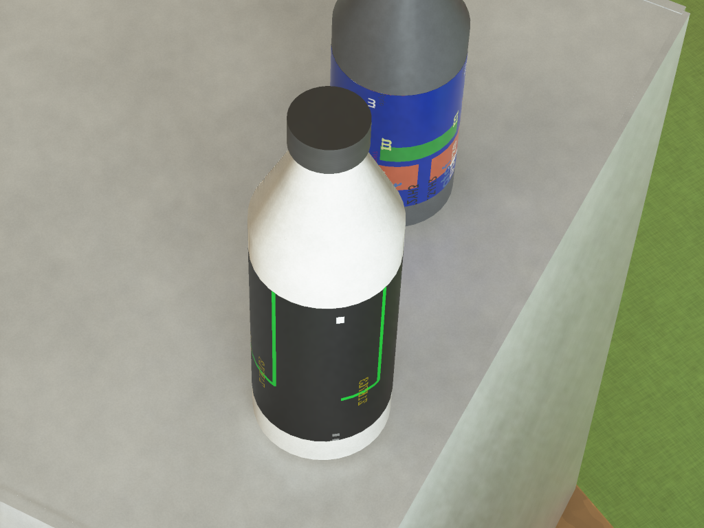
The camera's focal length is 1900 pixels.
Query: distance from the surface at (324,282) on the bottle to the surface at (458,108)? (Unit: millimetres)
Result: Approximately 167 millimetres.
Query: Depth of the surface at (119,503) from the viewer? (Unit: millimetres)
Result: The camera is 783 millimetres from the surface at (119,503).
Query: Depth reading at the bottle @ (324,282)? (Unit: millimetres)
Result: 696 millimetres or so.
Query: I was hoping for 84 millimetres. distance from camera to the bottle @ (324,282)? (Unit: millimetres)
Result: 696 millimetres, roughly.
